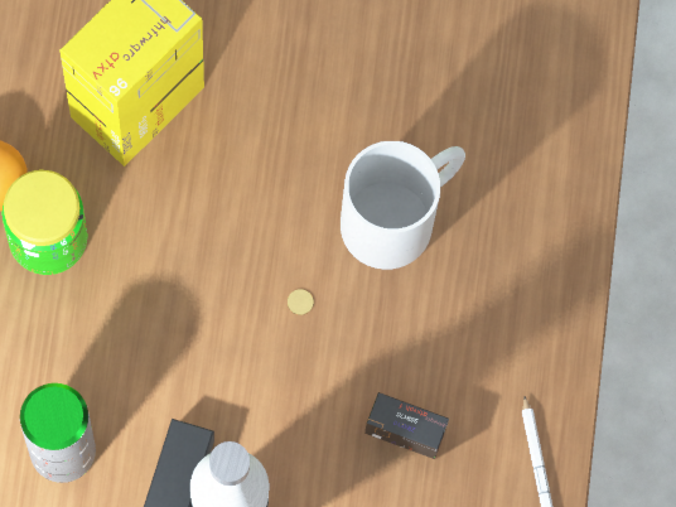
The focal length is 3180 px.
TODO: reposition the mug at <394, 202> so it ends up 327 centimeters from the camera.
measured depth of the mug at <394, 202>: 263 centimeters
